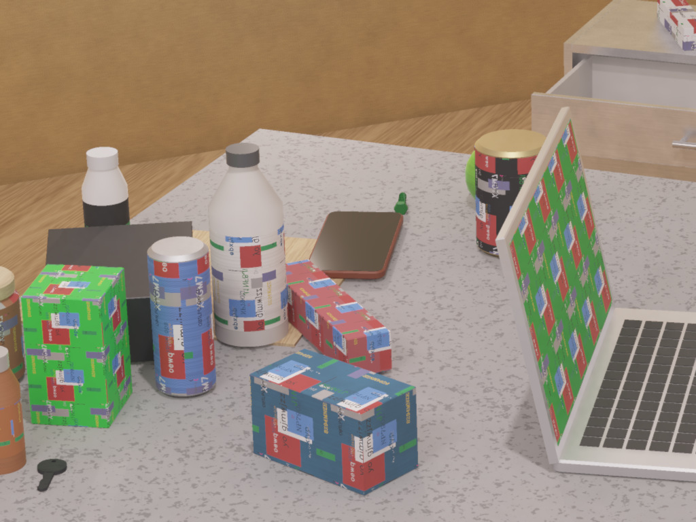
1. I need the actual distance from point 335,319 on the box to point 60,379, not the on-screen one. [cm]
26 cm
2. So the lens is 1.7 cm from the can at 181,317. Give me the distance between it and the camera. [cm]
It looks closer to 241 cm, so I'd double-check that 1.7 cm.
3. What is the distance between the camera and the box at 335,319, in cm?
249 cm
